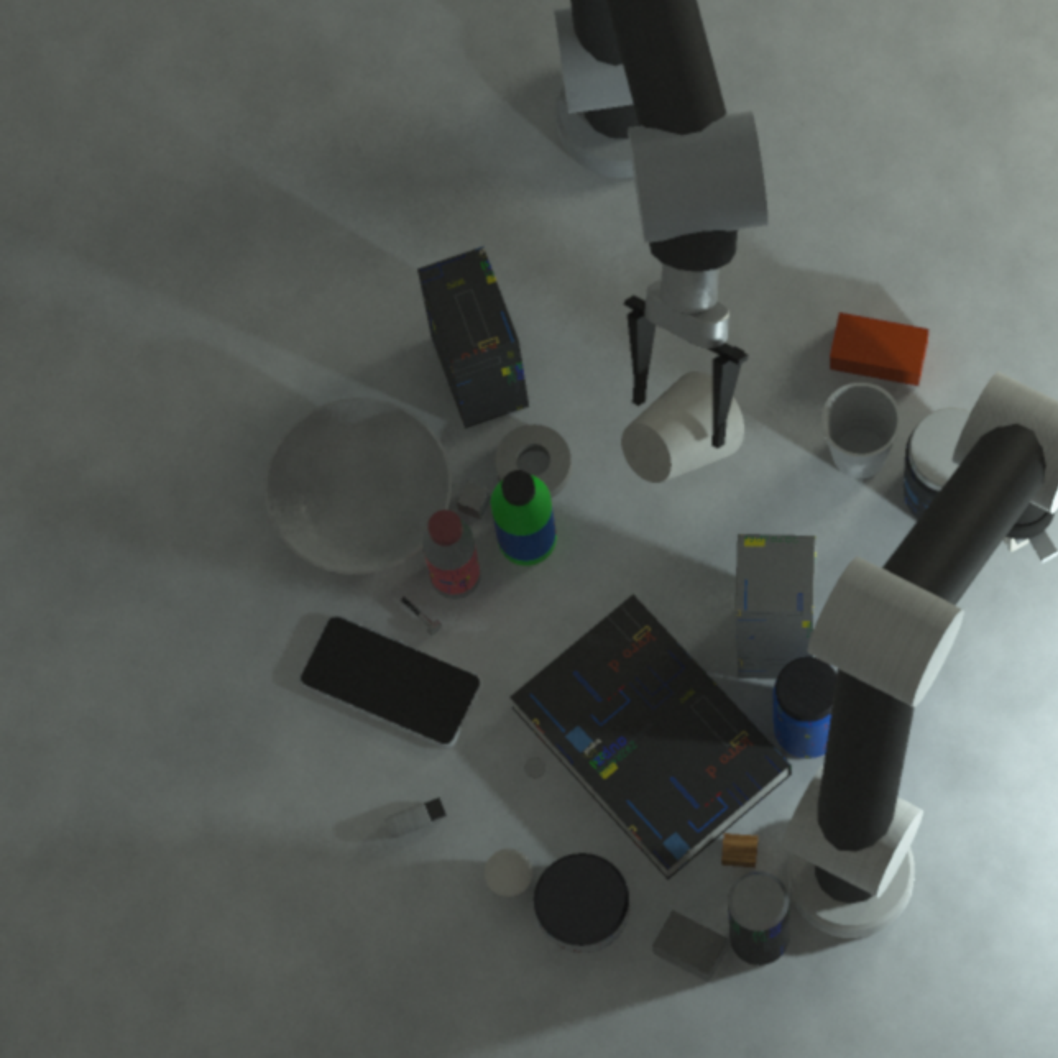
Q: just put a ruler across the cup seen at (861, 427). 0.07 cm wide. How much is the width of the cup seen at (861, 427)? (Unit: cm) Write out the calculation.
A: 0.07 cm can't be right, so I'll go by the picture.
Depth ≈ 431.7 cm
Opposite edges: (823, 430), (897, 430)
Apparent span = 897 - 823 = 74 px
Focal length ≈ 4720 px
True span = depth × apparent span / focal length = 431.7 × 74 / 4720 = 6.8 cm
